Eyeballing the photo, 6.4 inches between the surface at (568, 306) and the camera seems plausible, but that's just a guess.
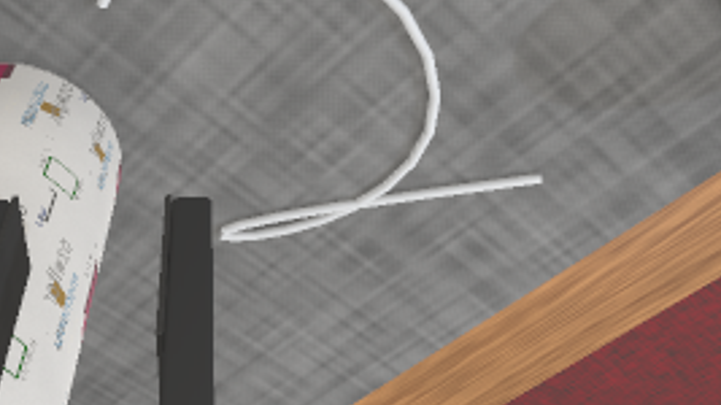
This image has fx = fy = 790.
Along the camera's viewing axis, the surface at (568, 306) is 12.1 inches out.
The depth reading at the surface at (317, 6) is 8.7 inches.
